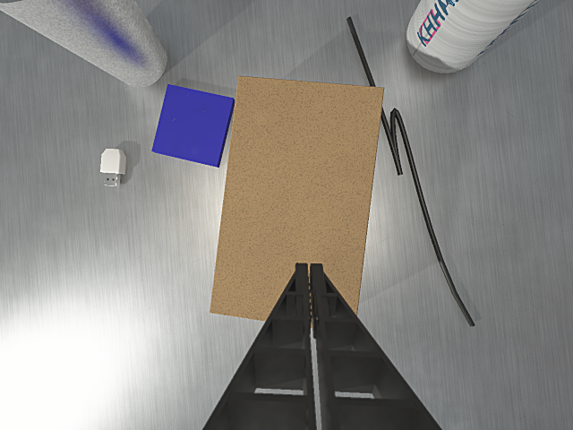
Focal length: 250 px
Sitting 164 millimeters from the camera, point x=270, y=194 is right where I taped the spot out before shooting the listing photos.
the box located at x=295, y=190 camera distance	163 millimeters
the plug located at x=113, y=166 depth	207 millimeters
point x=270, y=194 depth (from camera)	164 millimeters
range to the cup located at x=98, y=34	150 millimeters
